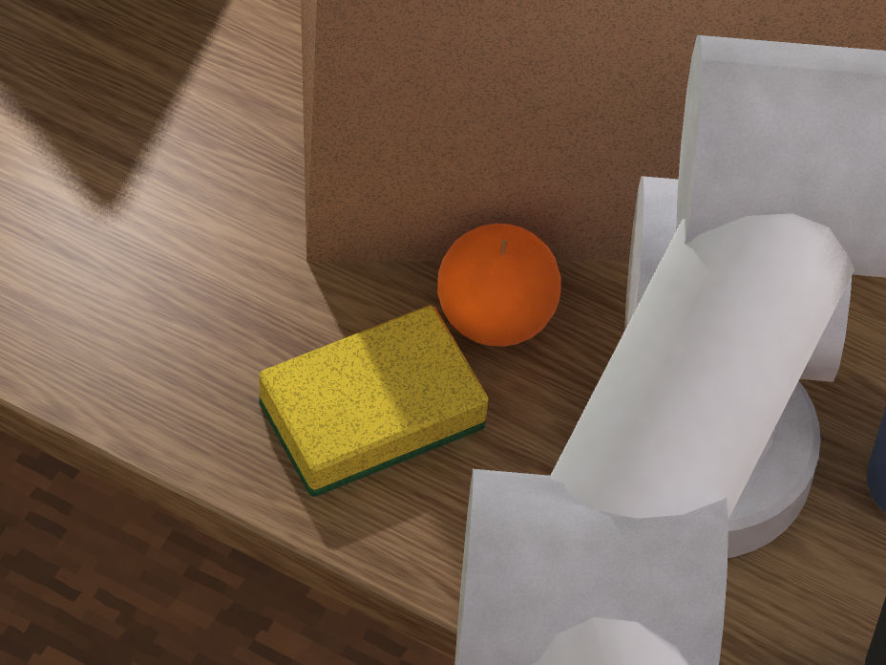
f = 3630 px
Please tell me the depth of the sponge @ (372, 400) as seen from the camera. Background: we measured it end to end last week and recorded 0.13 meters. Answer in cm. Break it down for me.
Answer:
Real size ≈ 13.0 cm (from the question)
Edges: (278, 437), (466, 362)
Apparent size = √((466 - 278)² + (437 - 362)²) = 202 px
Depth = focal length · real size / apparent size = 3630 · 13.0 / 202 = 233.6 cm
